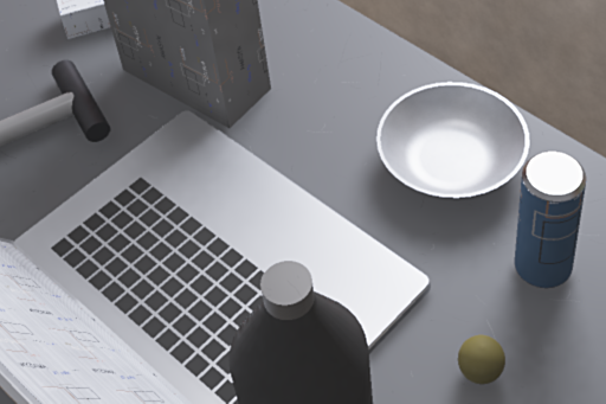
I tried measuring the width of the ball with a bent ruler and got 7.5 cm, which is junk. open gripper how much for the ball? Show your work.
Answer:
Depth ≈ 88.1 cm
Edge pixels: (458, 359), (504, 359)
Size in the image = 504 - 458 = 46 px
Focal length ≈ 1070 px
True size = depth × size in the image / focal length = 88.1 × 46 / 1070 = 3.8 cm
